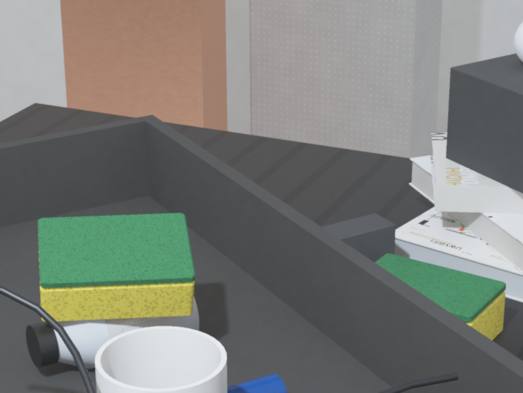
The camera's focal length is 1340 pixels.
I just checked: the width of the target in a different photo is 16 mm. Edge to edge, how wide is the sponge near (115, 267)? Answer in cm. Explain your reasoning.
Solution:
Distance ≈ 89.6 cm
Edge pixels: (39, 270), (192, 264)
Apparent span = sqrt((192 - 39)^2 + (270 - 264)^2) = 153 px
Physical span = distance * apparent span / focal length = 89.6 * 153 / 1340 = 10.2 cm
